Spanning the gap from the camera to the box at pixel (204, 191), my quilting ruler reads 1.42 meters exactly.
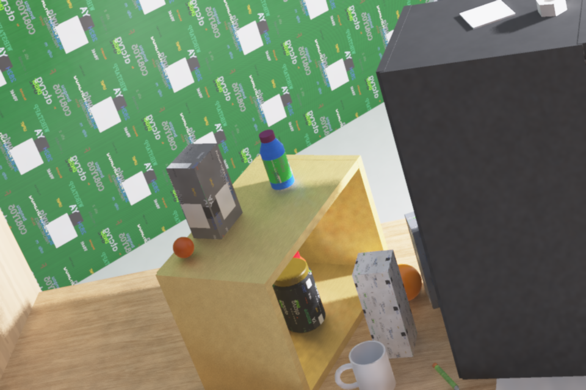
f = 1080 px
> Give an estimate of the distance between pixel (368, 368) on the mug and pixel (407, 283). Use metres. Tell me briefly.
0.19 meters
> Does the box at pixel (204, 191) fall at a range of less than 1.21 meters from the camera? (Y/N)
N
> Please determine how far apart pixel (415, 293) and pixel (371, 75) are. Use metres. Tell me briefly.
I get 1.85 meters.
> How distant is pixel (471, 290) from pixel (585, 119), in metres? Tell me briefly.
I get 0.27 meters.
